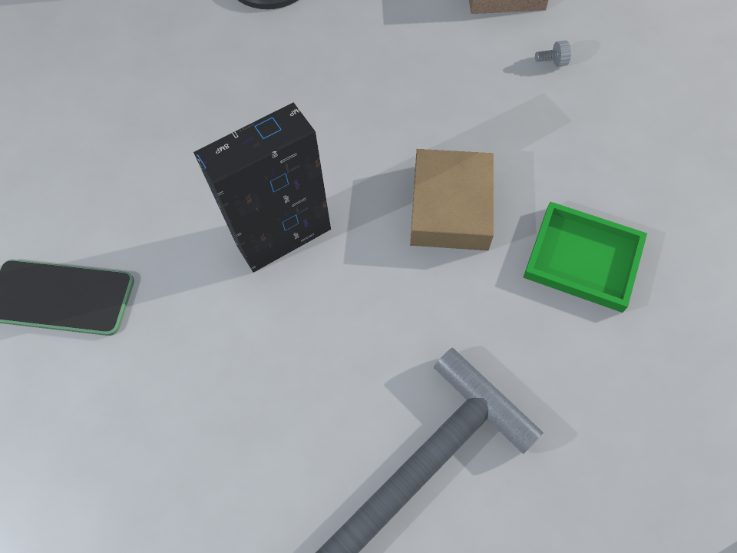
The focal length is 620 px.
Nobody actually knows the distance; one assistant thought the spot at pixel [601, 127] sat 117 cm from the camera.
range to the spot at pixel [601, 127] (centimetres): 71
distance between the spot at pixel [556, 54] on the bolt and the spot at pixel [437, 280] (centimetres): 33
